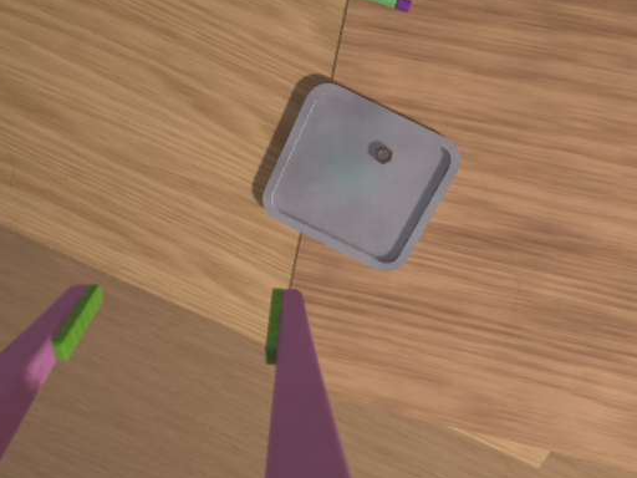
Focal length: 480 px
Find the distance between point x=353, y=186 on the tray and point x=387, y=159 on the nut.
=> 3.5 cm
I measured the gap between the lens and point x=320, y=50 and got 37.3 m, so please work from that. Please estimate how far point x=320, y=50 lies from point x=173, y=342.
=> 102.2 cm
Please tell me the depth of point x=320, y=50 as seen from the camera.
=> That 37.3 m doesn't fit this picture. I'd estimate 37.3 cm.
